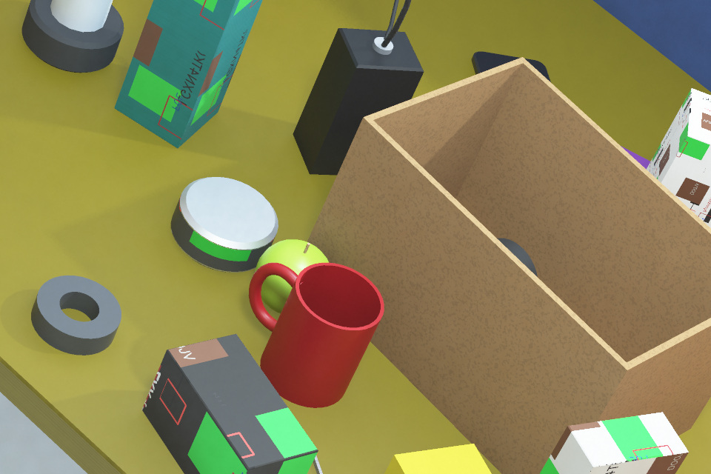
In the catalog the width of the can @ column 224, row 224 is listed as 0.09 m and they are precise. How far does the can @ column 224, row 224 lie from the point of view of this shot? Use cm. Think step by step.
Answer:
Physical size = 9.0 cm (as stated)
Edges: (177, 205), (271, 243)
Size in pixels = √((271 - 177)² + (243 - 205)²) = 101 px
Focal length ≈ 2510 px
Depth = focal length × physical size / size in pixels = 2510 × 9.0 / 101 = 223.7 cm
